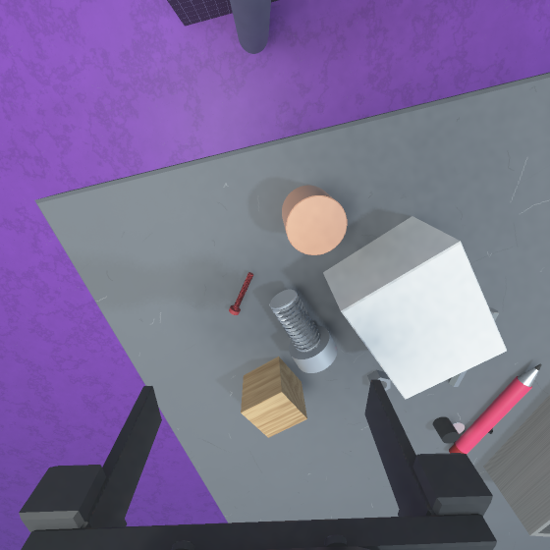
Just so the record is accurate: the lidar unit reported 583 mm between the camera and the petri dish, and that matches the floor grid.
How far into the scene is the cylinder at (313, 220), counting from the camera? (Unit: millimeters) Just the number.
139

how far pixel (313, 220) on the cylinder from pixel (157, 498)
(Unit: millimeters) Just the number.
2431

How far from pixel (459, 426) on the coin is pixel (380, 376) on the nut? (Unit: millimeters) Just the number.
117

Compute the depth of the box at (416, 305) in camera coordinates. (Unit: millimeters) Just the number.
146

